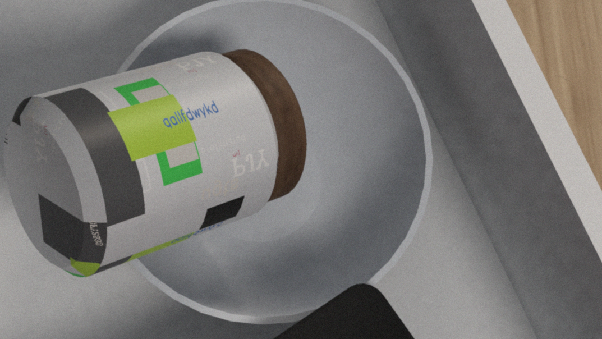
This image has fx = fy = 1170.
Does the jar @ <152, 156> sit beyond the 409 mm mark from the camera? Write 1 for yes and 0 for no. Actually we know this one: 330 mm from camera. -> 0
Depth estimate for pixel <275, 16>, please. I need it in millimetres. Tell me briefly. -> Depth: 408 mm.
